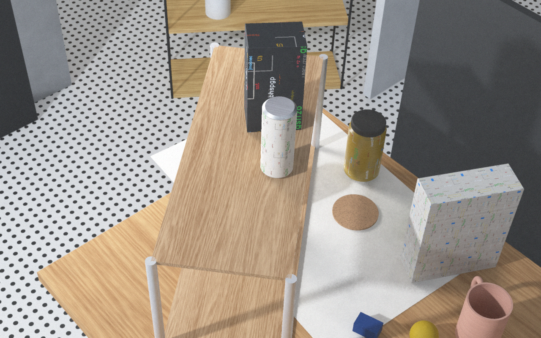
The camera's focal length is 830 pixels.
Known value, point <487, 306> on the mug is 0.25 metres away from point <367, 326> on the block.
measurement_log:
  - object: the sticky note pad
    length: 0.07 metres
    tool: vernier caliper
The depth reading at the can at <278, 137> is 1.52 metres.
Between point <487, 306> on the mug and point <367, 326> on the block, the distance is 0.25 metres.
